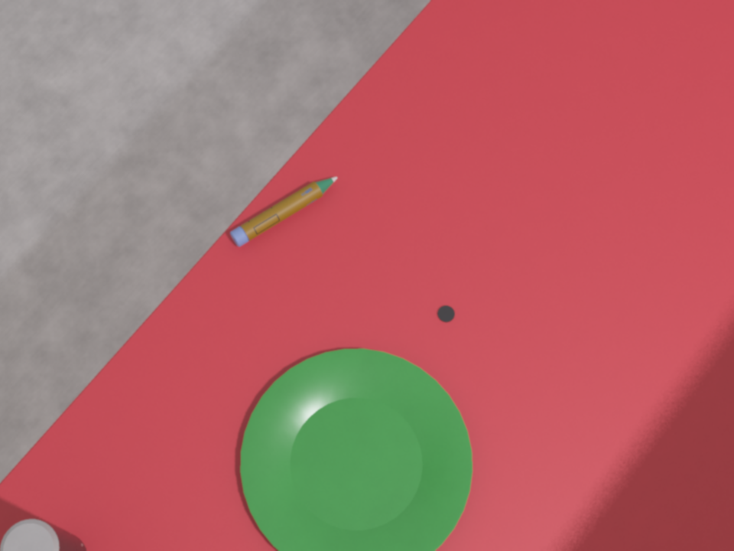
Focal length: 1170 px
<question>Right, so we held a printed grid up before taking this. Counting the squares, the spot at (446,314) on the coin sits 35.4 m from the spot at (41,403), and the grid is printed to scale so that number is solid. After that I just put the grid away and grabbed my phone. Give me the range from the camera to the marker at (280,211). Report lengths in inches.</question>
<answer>49.6 in</answer>
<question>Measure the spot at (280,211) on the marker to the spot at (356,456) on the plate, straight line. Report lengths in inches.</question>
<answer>10.8 in</answer>
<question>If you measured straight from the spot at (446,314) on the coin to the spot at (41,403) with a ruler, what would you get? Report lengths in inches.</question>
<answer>That 35.4 m doesn't fit this picture. I'd estimate 35.4 in.</answer>
